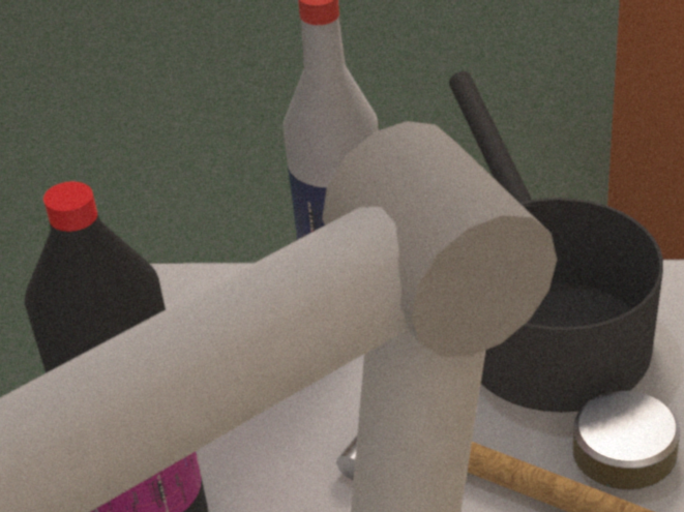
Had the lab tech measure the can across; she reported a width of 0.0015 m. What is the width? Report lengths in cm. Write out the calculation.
0.0015 m can't be right, so I'll go by the picture.
Depth ≈ 120.8 cm
Edge pixels: (573, 440), (678, 440)
Apparent size = 678 − 573 = 105 px
Focal length ≈ 1530 px
True size = depth × apparent size ÷ focal length = 120.8 × 105 ÷ 1530 = 8.3 cm
